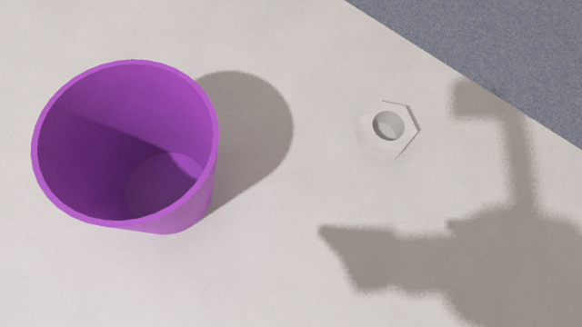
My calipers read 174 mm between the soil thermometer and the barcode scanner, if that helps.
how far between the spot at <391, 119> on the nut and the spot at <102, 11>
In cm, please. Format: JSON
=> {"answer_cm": 25.5}
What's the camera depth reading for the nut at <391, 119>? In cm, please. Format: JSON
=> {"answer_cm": 31.7}
